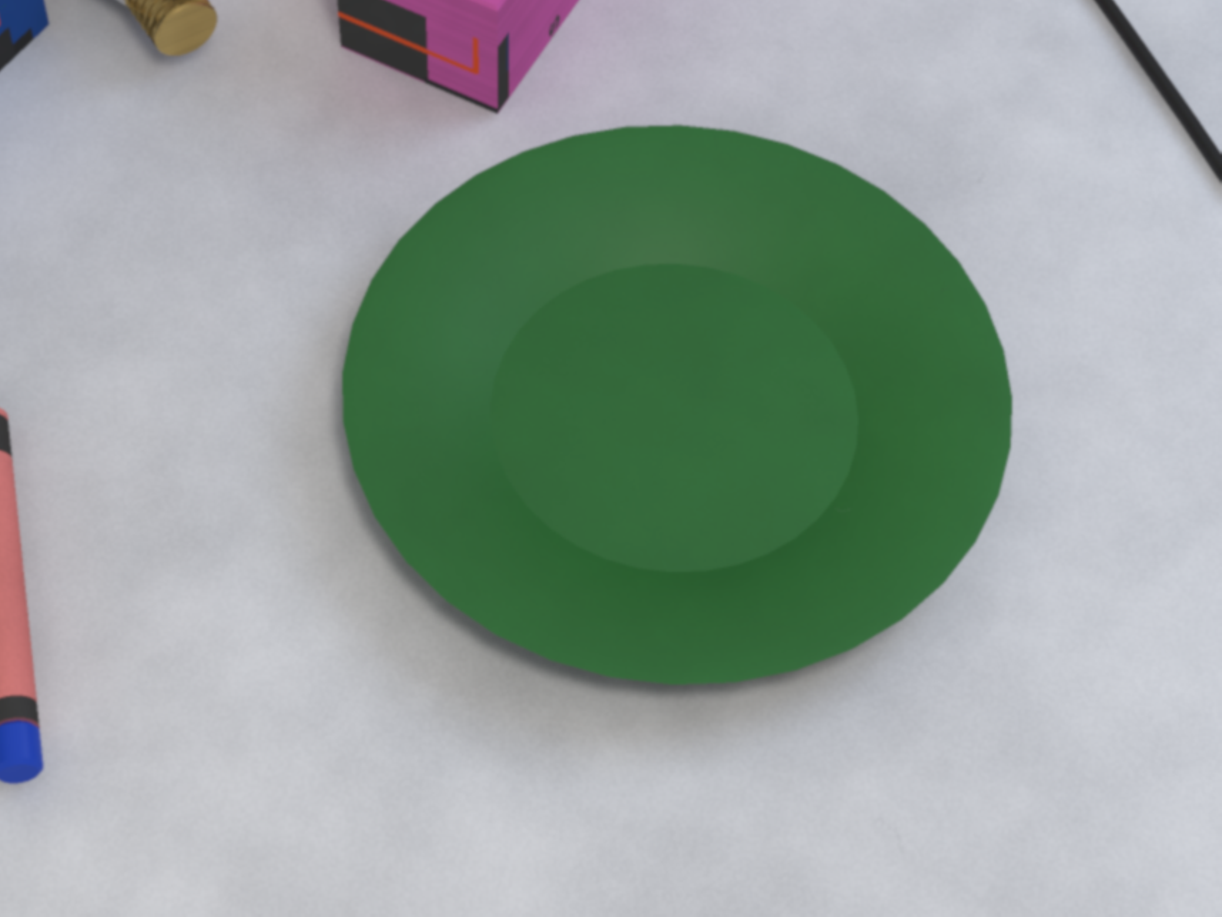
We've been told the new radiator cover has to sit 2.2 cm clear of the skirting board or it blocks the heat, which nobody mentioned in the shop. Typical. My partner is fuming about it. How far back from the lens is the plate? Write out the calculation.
Real size ~ 14.3 cm
Endpoints: (342, 405), (1011, 405)
Size in pixels = 1011 - 342 = 669 px
Focal length ~ 2580 px
Distance from the camera = focal length * real size / size in pixels = 2580 * 14.3 / 669 = 55.1 cm
